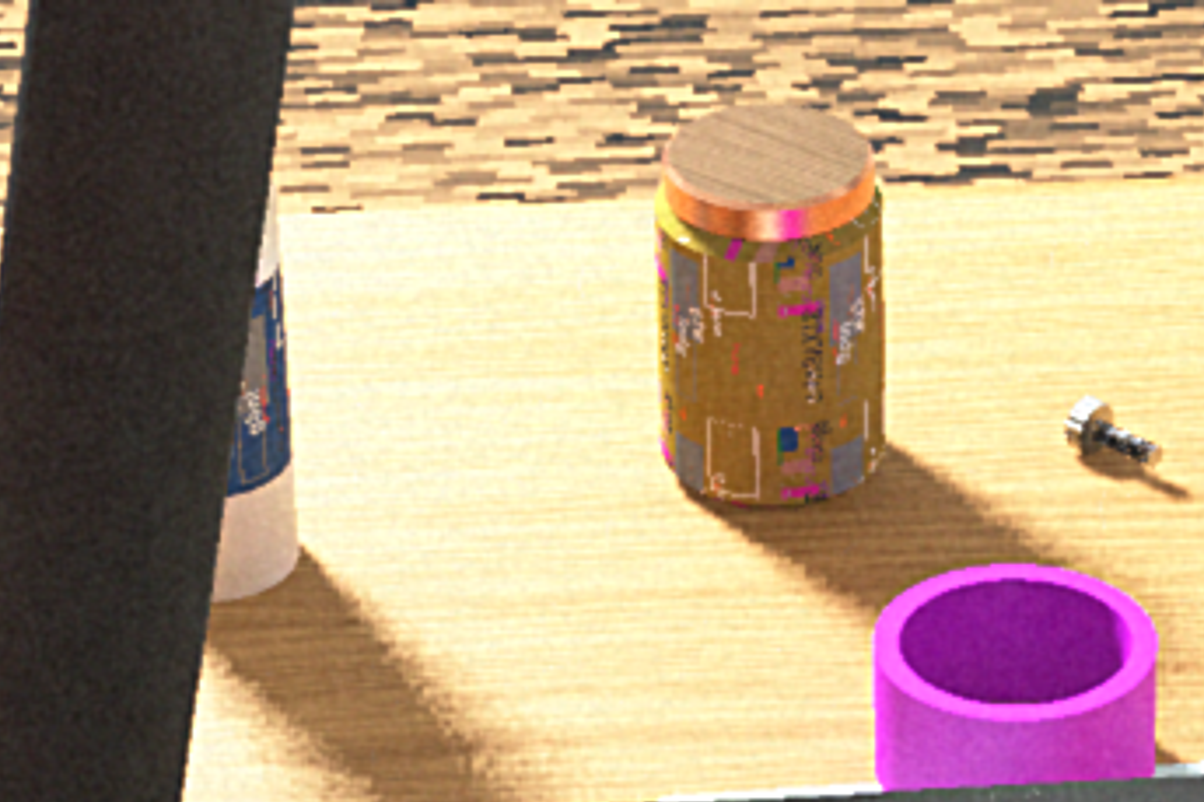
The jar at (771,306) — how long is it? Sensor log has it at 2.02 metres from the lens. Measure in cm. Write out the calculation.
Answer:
Distance = 202.0 cm, as given
Opposite edges: (770, 103), (770, 509)
Size in the image = 509 − 103 = 406 px
Focal length ≈ 8090 px
True size = distance × size in the image ÷ focal length = 202.0 × 406 ÷ 8090 = 10.1 cm
